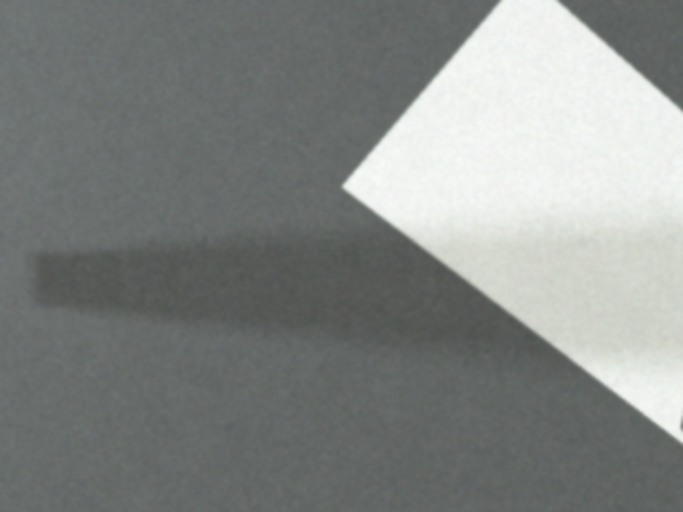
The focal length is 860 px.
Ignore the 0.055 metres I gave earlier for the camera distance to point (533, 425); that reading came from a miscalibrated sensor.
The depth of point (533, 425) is 0.116 metres.
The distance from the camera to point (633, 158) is 0.101 metres.
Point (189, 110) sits 0.097 metres from the camera.
